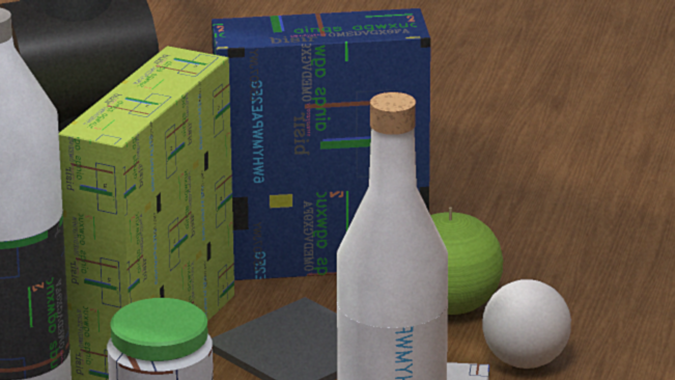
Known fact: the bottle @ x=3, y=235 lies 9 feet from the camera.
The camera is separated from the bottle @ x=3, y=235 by 9 feet.
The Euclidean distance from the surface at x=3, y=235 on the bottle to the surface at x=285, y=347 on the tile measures 1 foot.
